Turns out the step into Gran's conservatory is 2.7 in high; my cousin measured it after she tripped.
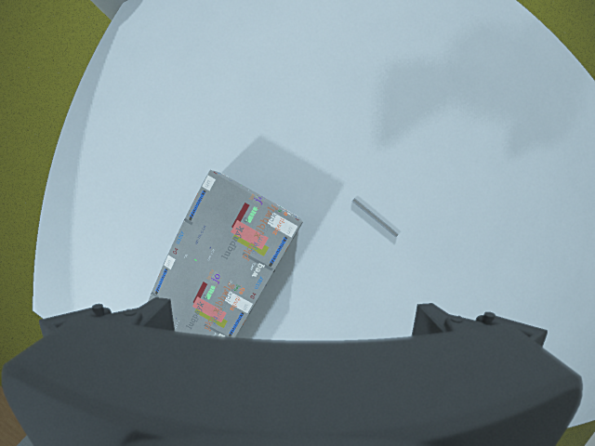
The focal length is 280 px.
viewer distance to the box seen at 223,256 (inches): 7
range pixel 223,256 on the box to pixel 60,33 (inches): 59
